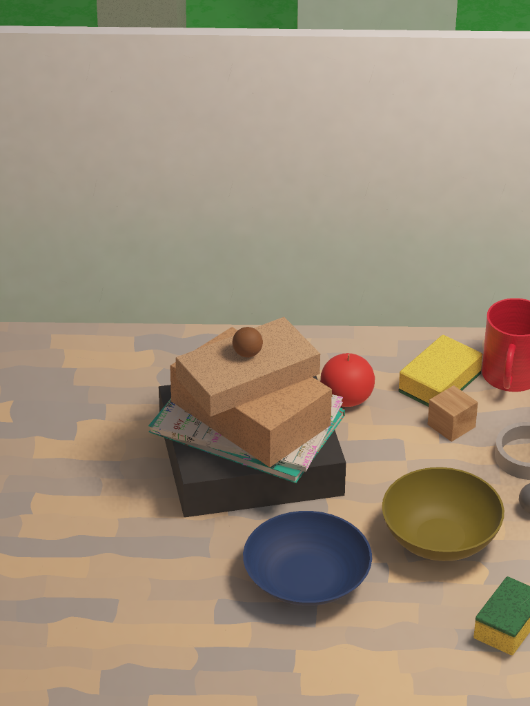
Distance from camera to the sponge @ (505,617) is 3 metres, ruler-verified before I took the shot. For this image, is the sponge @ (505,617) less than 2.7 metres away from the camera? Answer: nope
